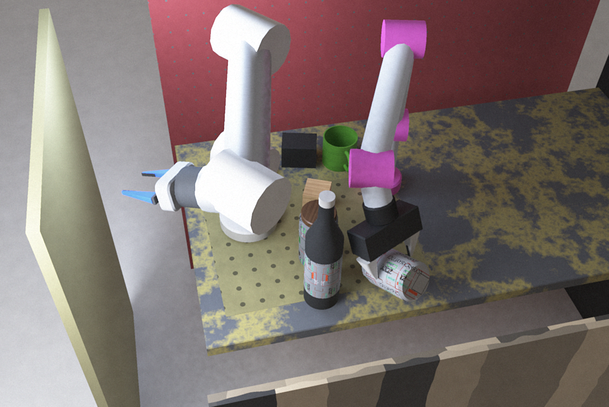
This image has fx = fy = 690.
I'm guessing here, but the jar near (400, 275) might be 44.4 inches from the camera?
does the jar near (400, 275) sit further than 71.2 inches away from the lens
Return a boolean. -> False
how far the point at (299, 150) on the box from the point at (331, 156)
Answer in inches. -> 3.3 inches
